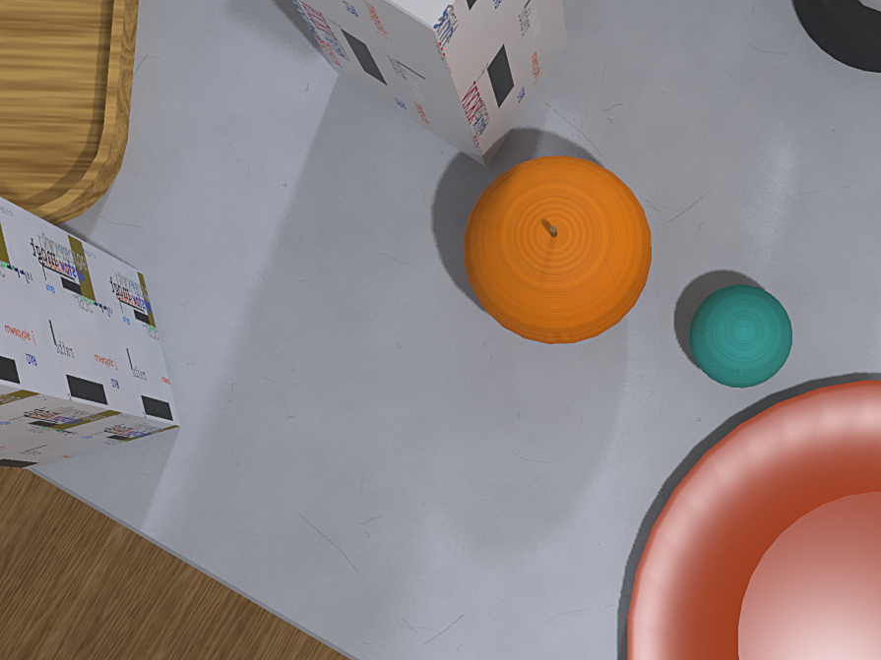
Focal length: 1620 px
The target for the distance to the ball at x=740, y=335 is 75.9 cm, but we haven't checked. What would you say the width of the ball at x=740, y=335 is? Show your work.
Depth ≈ 65.8 cm
Opposite edges: (689, 335), (791, 335)
Size in the image = 791 − 689 = 102 px
Physical size = depth × size in the image / focal length = 65.8 × 102 / 1620 = 4.1 cm
